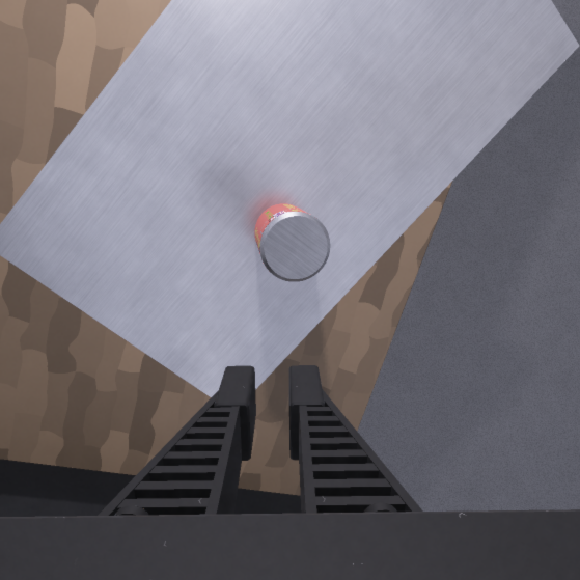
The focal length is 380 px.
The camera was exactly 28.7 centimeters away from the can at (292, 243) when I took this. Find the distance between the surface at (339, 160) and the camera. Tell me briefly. The camera is 35.3 centimeters from the surface at (339, 160).
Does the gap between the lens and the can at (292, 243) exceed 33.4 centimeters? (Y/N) N
